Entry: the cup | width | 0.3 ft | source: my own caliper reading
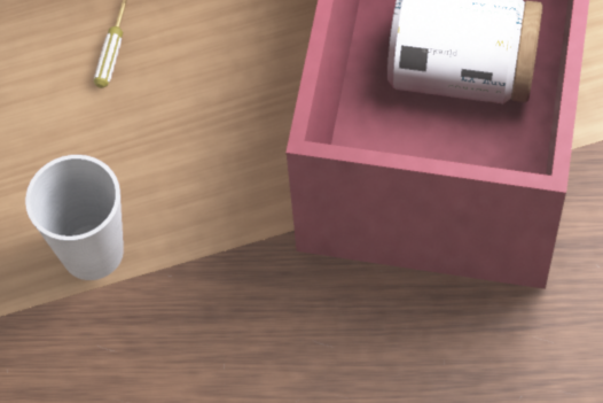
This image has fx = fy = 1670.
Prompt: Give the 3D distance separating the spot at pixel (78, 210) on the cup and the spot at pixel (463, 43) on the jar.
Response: I get 1.5 ft.

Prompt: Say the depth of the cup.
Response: It's 5.9 ft away.

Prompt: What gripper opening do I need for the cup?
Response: That's given as 0.3 ft.

